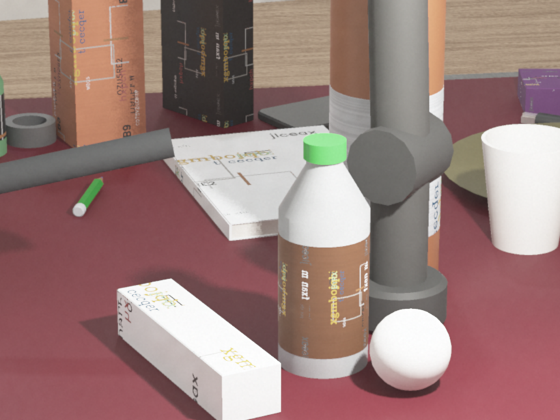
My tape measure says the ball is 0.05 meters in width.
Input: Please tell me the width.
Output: 0.05 meters
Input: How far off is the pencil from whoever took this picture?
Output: 1.66 meters
